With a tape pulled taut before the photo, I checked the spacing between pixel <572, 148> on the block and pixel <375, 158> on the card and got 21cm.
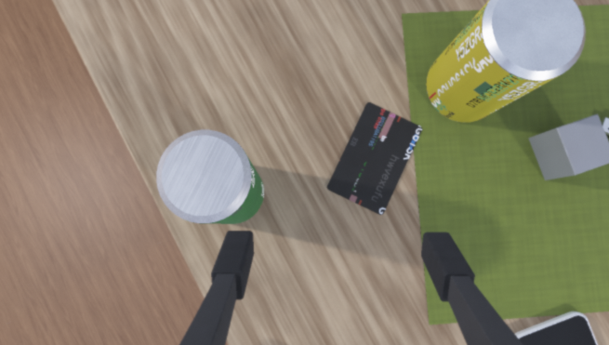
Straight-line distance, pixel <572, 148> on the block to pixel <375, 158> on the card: 21cm.
